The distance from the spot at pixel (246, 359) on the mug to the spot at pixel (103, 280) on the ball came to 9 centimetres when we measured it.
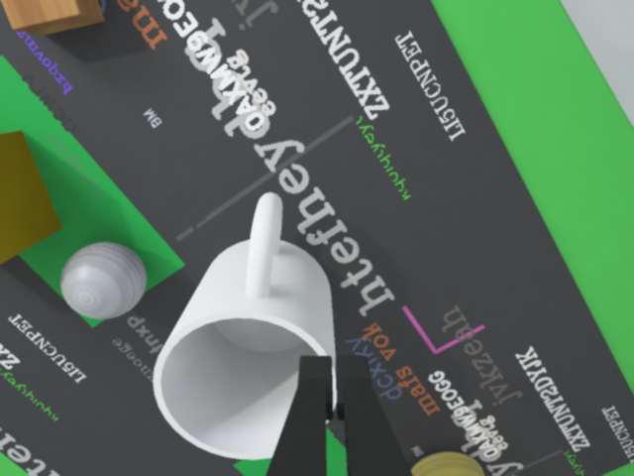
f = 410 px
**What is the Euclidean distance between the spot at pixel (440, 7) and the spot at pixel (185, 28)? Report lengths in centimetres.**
I get 11.8 centimetres.

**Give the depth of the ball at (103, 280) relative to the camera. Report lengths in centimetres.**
That's 19.7 centimetres.

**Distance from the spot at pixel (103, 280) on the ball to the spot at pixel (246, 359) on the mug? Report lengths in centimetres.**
The answer is 9 centimetres.

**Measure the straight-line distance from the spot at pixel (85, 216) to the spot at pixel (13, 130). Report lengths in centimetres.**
It comes to 5.3 centimetres.

